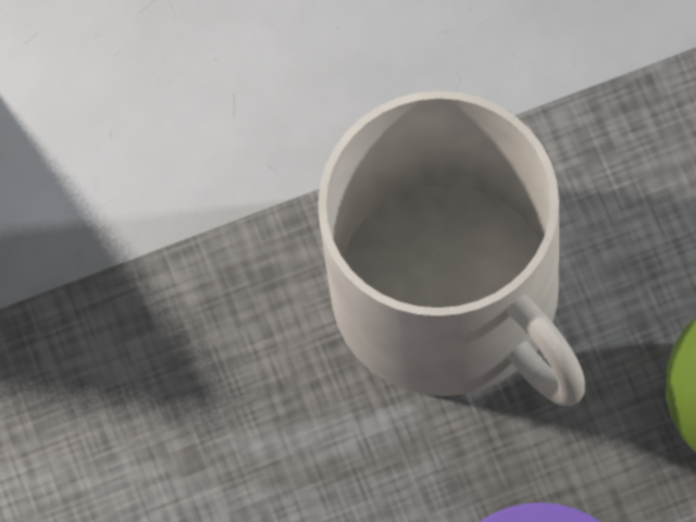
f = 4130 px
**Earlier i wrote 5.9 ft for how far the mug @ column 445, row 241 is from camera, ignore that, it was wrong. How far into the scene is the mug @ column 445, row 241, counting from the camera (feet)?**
Approx. 5.4 ft

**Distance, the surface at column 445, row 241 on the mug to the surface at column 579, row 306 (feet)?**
Approx. 0.2 ft

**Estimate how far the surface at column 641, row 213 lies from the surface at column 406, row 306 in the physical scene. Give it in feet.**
Approx. 0.5 ft

